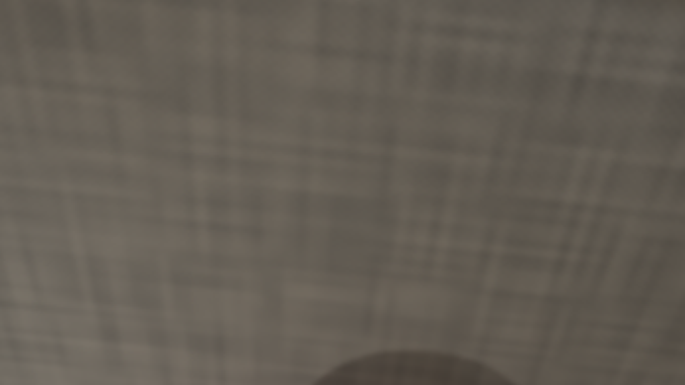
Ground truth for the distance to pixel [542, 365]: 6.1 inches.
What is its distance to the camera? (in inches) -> 6.1 inches
